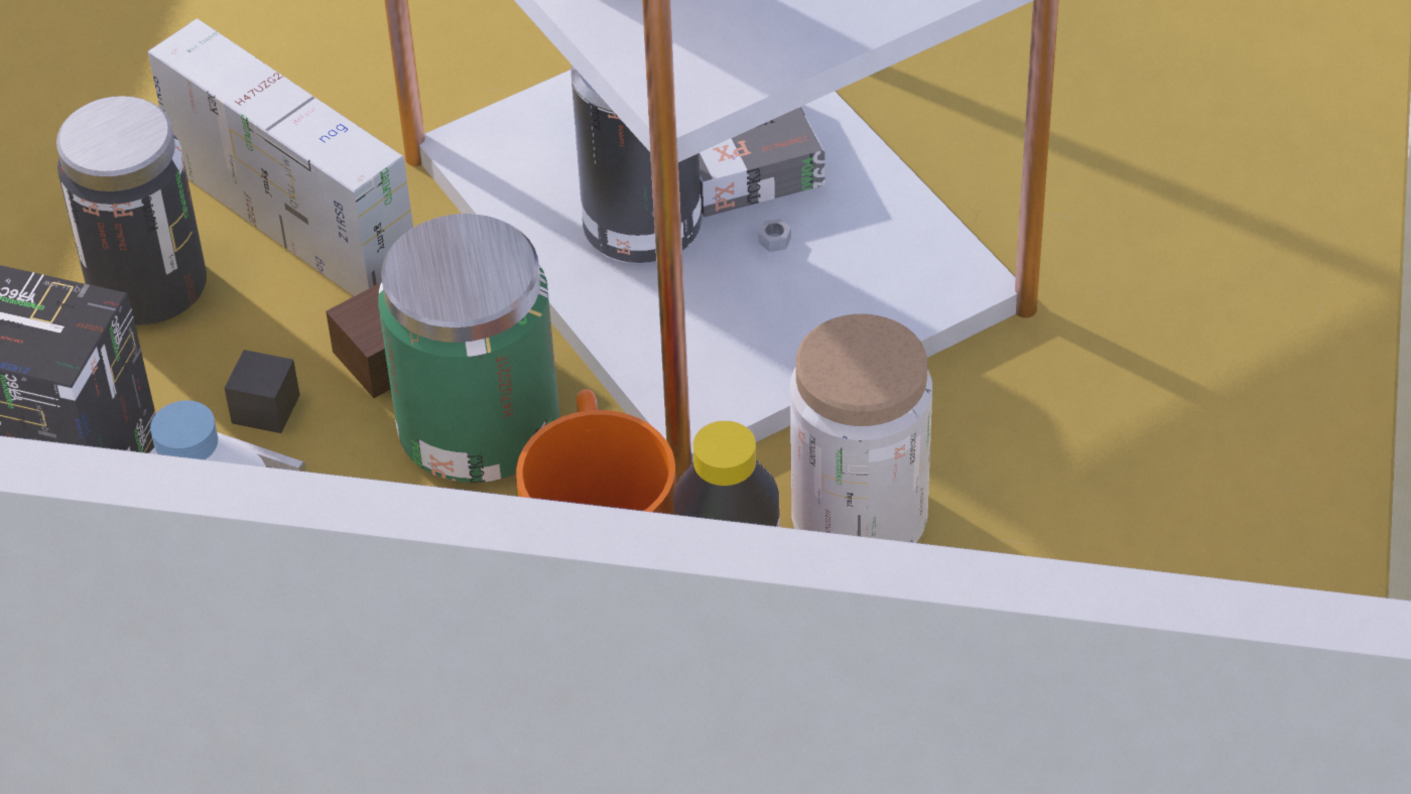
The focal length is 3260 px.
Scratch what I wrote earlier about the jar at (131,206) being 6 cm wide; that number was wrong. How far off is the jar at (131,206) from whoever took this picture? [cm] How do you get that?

Actual size ≈ 6.5 cm
Edge pixels: (70, 222), (191, 197)
Size in pixels = √((191 − 70)² + (222 − 197)²) = 124 px
Depth = focal length × actual size ÷ size in pixels = 3260 × 6.5 ÷ 124 = 170.9 cm
